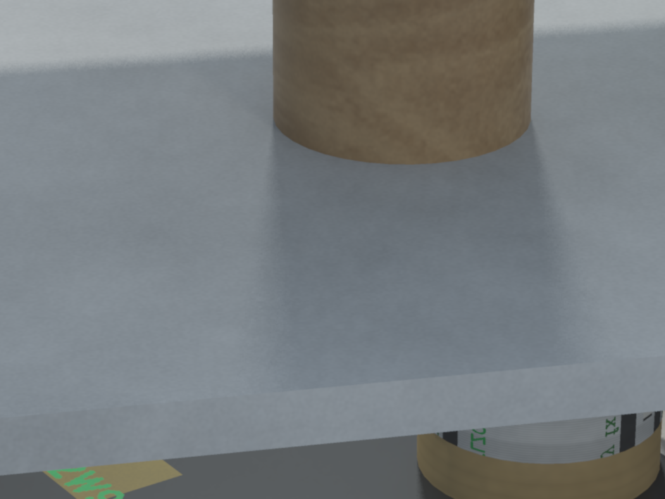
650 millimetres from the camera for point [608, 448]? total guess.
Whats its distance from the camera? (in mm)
748 millimetres
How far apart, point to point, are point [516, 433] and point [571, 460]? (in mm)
15 millimetres
